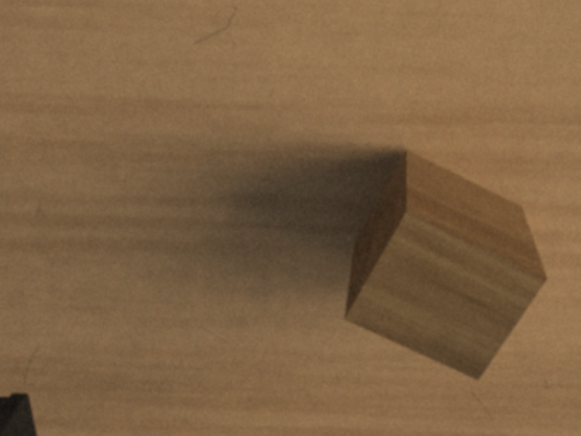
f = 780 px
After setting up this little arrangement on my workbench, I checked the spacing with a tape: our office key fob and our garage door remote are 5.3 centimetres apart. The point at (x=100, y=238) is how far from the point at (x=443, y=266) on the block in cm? 6.6 centimeters.
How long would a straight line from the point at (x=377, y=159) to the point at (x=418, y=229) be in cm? 2.7 centimeters.
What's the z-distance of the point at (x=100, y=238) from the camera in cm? 14.5 centimeters.
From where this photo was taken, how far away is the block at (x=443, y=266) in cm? 11 centimeters.
